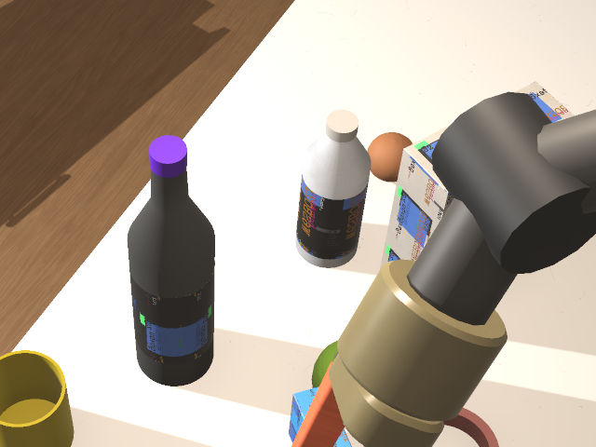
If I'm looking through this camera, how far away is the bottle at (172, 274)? 1019 mm
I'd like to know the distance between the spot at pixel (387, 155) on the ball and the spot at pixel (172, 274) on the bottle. 365 mm
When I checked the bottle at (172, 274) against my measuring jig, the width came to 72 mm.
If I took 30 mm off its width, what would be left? 42 mm
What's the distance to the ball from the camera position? 1256 mm
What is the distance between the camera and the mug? 1125 mm
